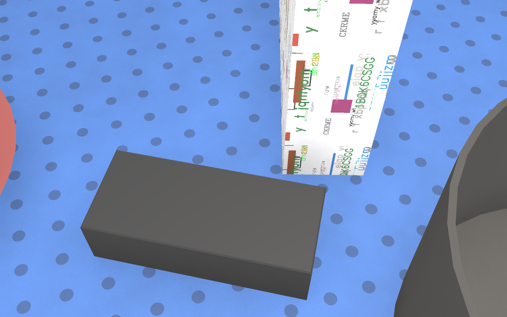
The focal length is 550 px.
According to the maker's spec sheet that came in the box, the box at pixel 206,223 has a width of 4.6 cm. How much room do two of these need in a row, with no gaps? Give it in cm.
Going by the figure you gave, it's 9.2 cm.
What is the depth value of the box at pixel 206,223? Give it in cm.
21.8 cm from the camera.
